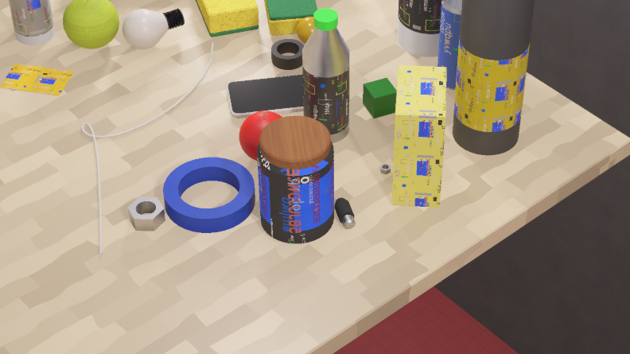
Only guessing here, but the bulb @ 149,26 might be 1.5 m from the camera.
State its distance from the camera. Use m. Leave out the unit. 1.88
